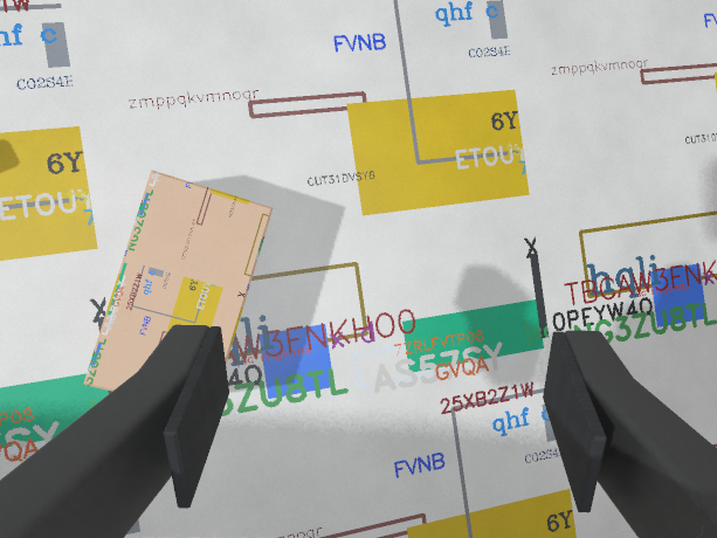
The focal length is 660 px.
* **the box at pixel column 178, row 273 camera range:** 23.1 centimeters.
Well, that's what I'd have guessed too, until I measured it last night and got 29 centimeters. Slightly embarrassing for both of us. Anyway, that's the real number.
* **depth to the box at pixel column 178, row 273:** 29 centimeters.
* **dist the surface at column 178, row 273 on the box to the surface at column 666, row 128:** 29.5 centimeters.
